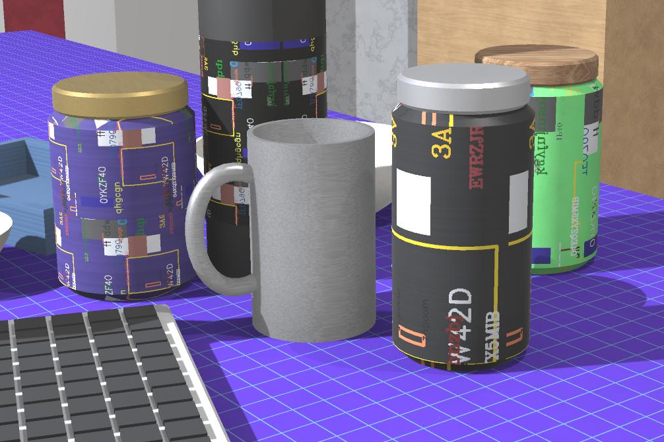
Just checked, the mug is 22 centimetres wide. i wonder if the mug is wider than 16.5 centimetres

yes

